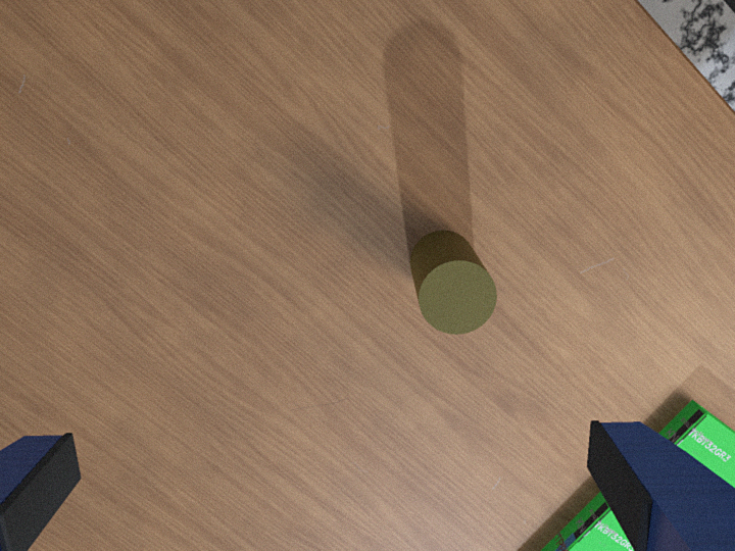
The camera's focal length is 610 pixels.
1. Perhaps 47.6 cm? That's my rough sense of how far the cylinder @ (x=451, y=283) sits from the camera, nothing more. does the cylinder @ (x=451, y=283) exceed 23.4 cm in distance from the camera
yes
